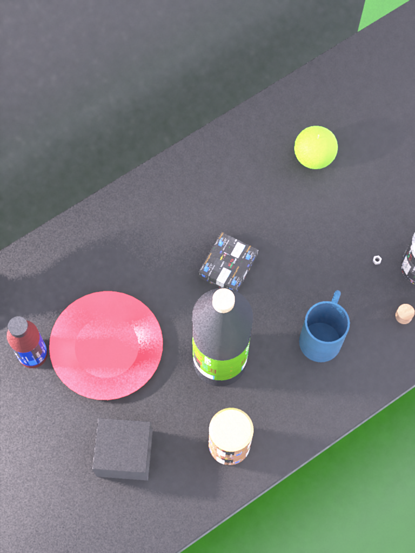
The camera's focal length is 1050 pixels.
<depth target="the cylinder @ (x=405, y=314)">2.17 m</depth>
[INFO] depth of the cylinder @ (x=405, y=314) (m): 2.17
